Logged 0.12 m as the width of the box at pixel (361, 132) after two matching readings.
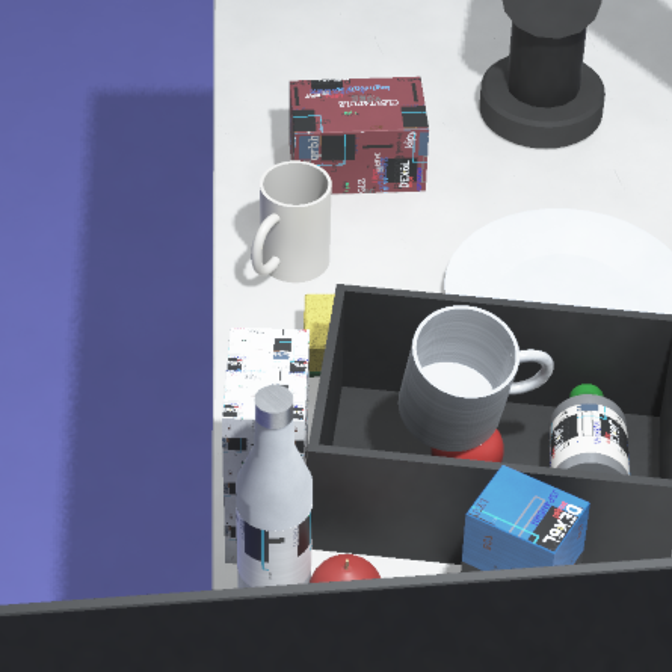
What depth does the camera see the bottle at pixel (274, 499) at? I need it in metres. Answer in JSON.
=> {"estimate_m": 1.57}
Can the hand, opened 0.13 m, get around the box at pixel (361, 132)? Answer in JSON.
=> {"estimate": true}
